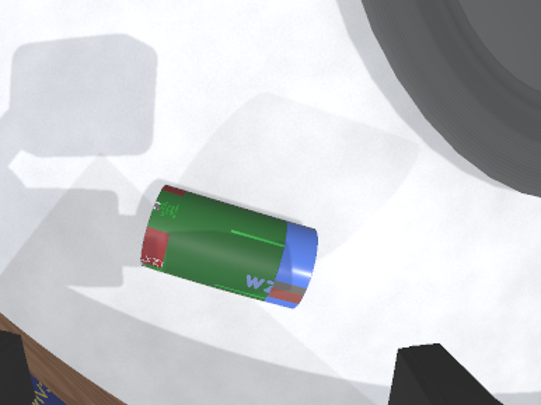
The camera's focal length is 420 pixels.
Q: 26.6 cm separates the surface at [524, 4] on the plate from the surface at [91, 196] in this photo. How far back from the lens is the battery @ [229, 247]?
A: around 17.9 cm
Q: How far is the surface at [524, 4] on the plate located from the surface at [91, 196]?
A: 26.6 cm
